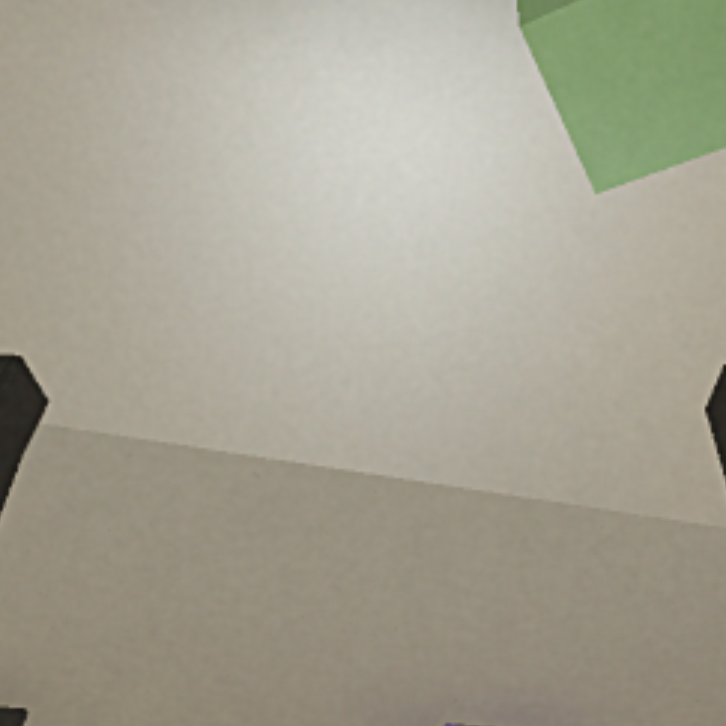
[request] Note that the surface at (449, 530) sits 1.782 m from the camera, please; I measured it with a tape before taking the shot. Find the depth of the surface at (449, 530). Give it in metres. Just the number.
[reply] 1.782
